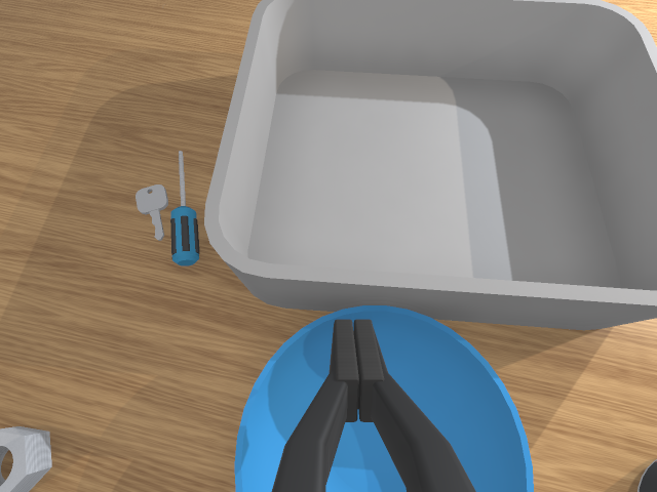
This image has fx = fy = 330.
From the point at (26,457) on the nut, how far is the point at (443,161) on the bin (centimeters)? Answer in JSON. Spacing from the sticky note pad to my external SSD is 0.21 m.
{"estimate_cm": 31.3}
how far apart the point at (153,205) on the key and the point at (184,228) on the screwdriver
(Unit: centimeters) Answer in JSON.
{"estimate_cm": 4.4}
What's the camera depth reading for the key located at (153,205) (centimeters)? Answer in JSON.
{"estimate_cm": 24}
